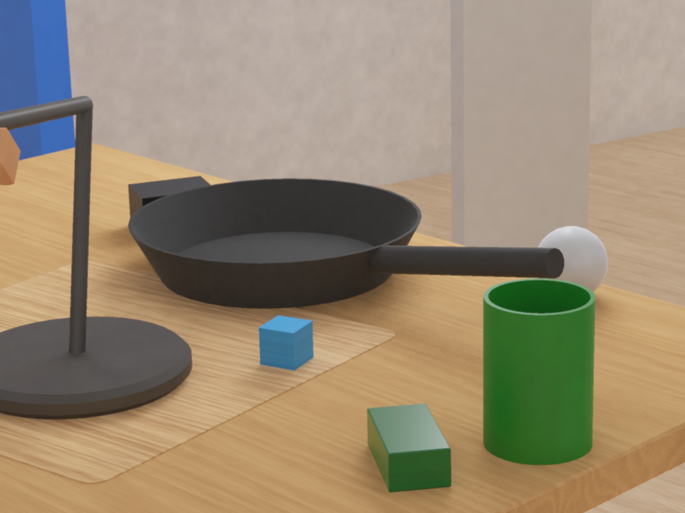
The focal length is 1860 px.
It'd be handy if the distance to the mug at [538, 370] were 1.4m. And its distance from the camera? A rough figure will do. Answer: 1.14m
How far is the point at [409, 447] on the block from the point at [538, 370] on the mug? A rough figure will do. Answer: 0.09m
